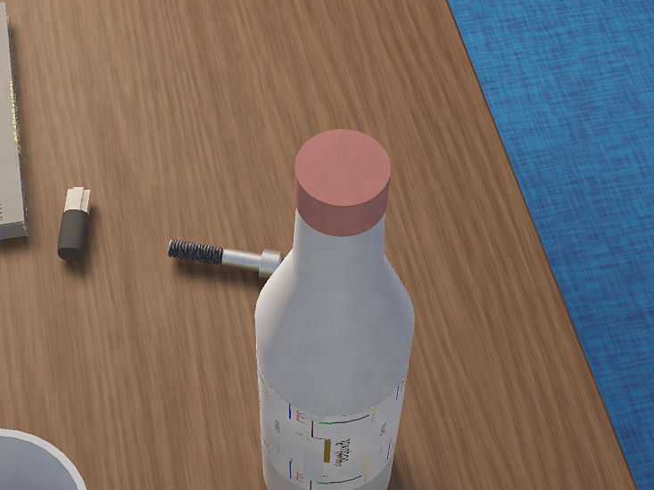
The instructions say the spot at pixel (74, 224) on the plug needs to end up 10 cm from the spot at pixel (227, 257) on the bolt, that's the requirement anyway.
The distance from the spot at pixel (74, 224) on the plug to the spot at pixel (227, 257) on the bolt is 8.1 cm.
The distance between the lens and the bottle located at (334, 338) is 43.4 cm.
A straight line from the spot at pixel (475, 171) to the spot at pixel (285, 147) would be 10.5 cm long.
